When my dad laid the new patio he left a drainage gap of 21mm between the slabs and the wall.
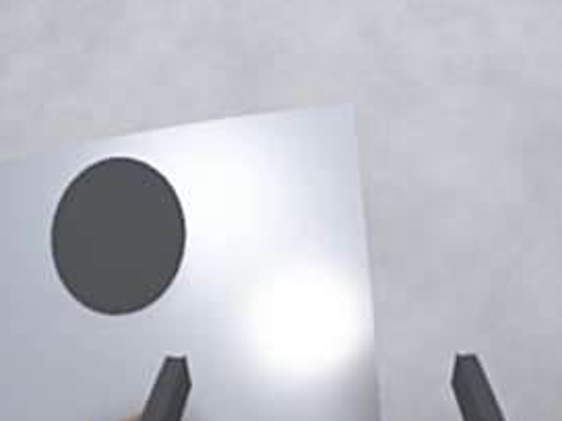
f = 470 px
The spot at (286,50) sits 282mm from the camera.
